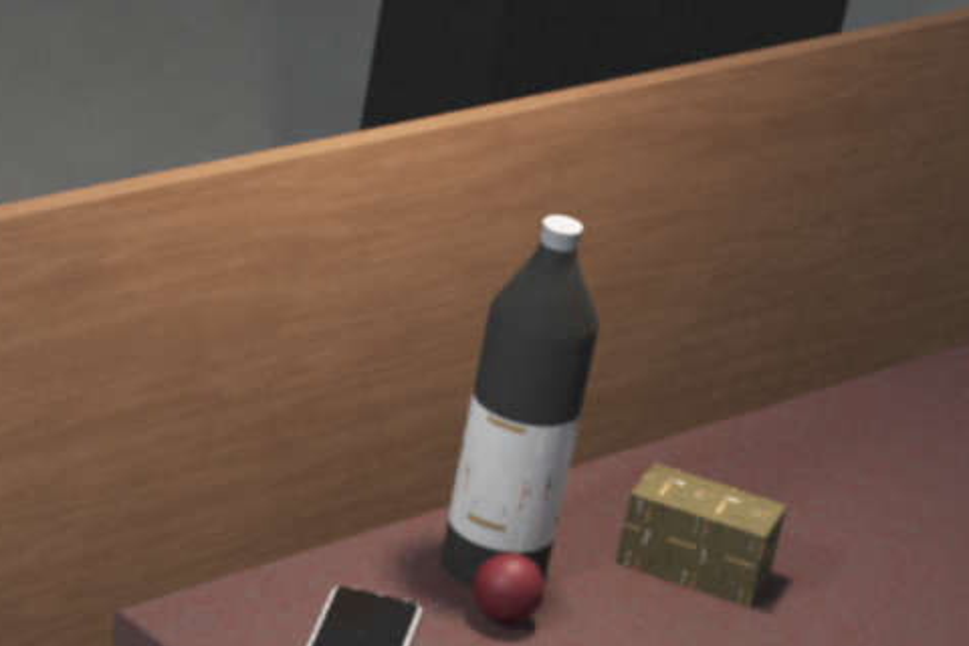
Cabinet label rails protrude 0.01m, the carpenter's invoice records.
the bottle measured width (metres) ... 0.09
